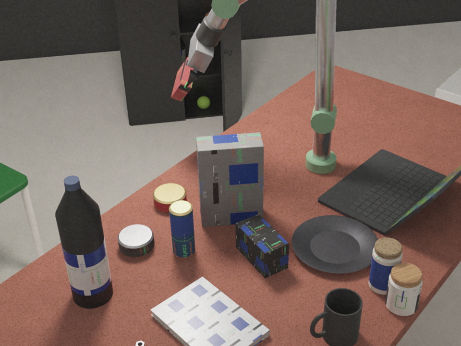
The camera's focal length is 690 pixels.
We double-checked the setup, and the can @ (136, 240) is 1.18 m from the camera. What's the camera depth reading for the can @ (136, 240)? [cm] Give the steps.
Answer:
Depth = 118.0 cm (as stated)
Answer: 118.0 cm
